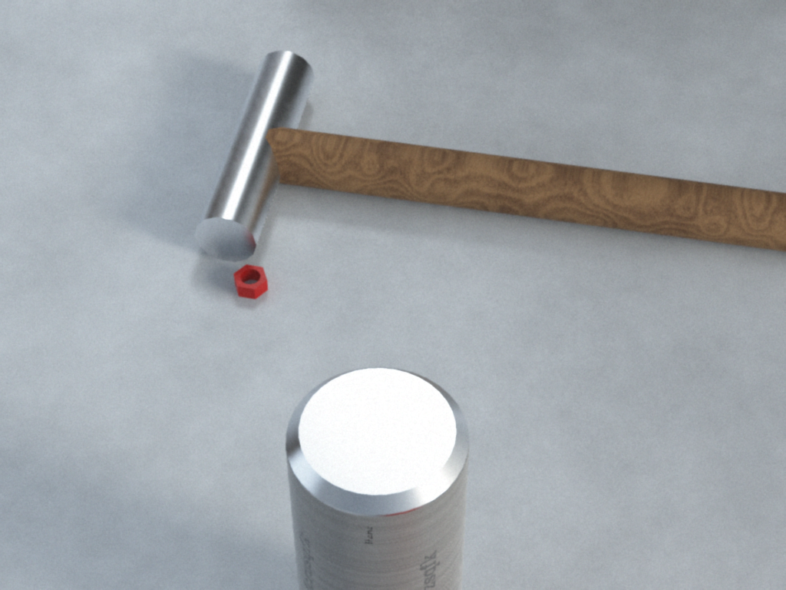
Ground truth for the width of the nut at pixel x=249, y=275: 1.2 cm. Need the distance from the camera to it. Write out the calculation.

True size ~ 1.2 cm, as given
Edge pixels: (236, 286), (265, 277)
Size in the image = sqrt((265 - 236)**2 + (286 - 277)**2) = 30 px
Focal length ~ 1590 px
Distance from the camera = focal length * true size / size in the image = 1590 * 1.2 / 30 = 63.6 cm
